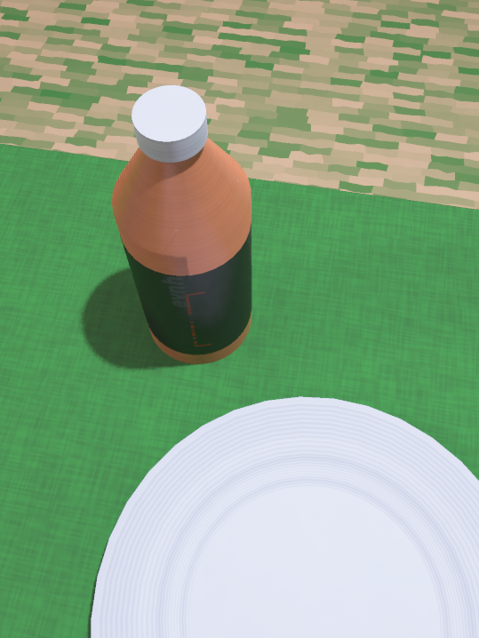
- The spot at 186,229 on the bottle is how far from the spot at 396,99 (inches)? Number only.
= 62.1
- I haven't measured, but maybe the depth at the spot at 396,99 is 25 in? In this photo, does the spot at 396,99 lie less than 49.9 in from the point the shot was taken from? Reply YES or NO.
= NO
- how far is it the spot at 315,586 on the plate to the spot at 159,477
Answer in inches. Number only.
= 3.9
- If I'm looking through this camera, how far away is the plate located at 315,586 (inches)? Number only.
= 14.5
